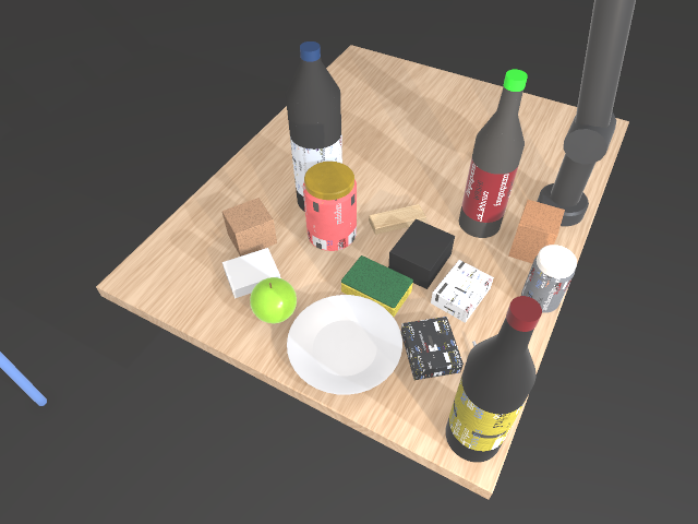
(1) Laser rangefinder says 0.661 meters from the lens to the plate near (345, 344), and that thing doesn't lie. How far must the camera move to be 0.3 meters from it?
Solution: 0.361 meters
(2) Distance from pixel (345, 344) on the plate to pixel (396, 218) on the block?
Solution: 0.213 meters
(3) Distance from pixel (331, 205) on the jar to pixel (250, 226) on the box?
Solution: 0.117 meters
